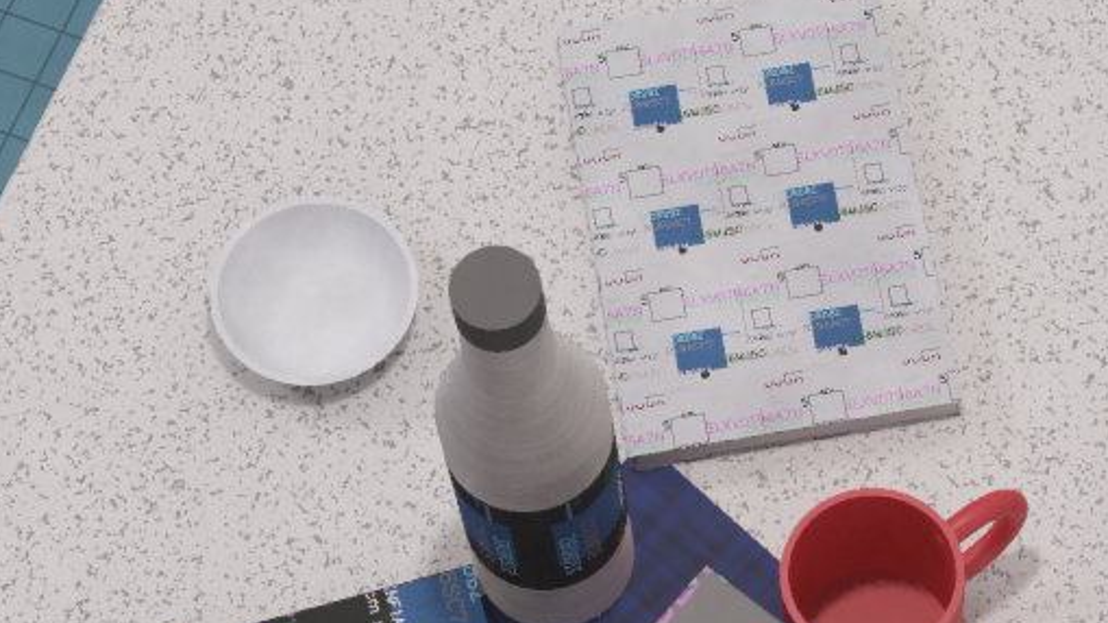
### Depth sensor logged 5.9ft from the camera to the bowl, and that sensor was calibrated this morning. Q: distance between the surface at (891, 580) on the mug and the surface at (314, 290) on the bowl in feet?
1ft

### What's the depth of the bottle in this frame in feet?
It's 5.2ft away.

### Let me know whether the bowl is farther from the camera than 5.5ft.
Yep.

